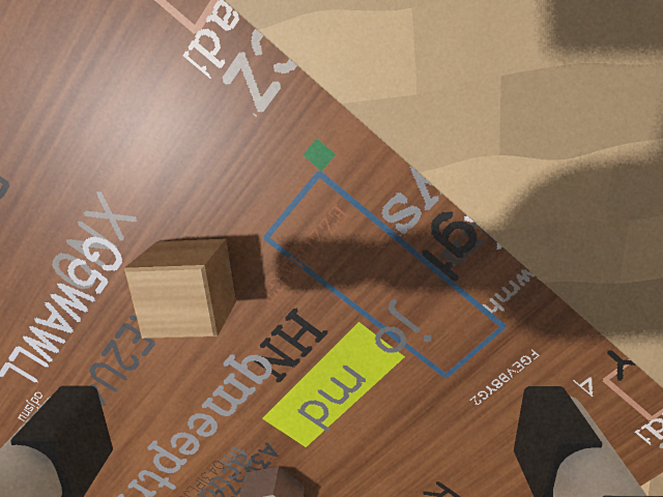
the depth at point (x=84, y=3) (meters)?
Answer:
0.153 meters.
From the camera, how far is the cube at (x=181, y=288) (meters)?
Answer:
0.158 meters.
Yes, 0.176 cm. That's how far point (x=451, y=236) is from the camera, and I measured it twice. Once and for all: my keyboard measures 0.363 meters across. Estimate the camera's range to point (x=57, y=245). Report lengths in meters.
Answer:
0.188 meters.
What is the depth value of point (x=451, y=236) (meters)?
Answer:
That 0.176 cm doesn't fit this picture. I'd estimate 0.176 meters.
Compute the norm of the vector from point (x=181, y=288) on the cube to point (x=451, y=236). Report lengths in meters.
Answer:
0.106 meters.
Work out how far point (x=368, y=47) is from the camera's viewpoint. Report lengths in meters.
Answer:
0.153 meters.
